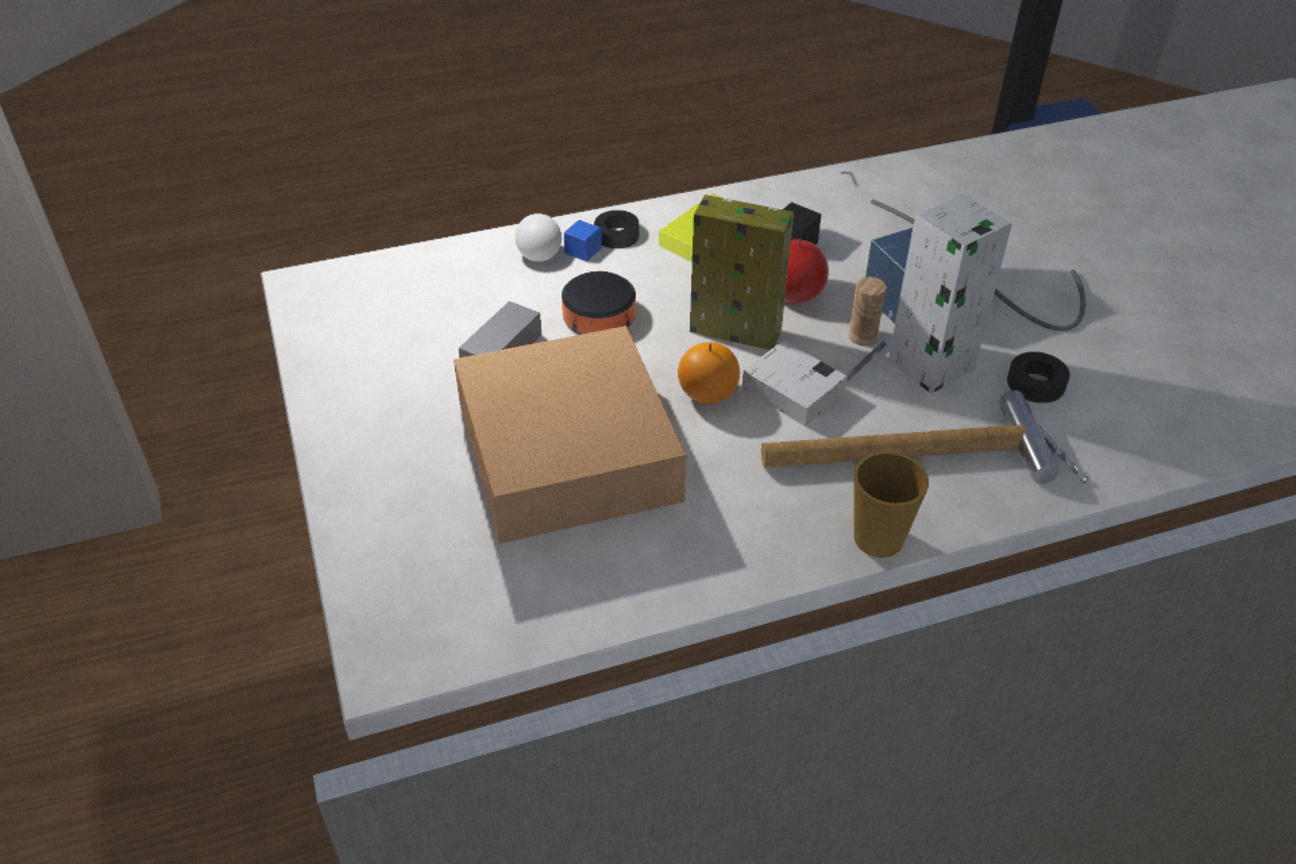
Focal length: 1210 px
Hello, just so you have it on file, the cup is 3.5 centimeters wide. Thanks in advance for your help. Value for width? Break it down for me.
Real span ≈ 3.5 cm (given)
So the width is 3.5 cm.
